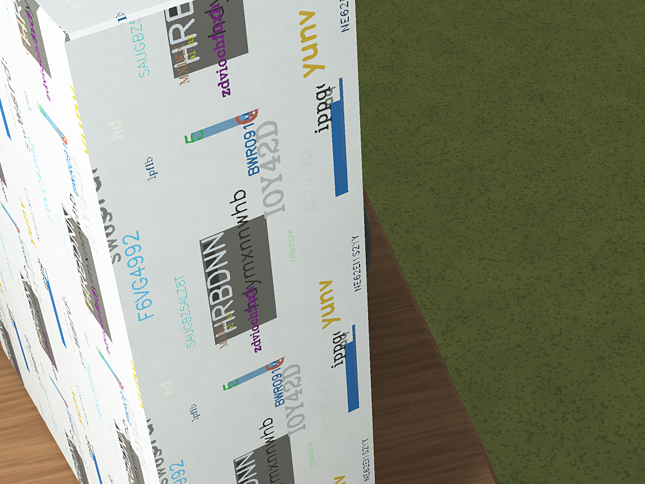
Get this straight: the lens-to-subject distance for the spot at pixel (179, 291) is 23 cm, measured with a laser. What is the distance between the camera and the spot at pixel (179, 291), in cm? 23
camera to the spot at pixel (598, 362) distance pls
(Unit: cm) 164.1
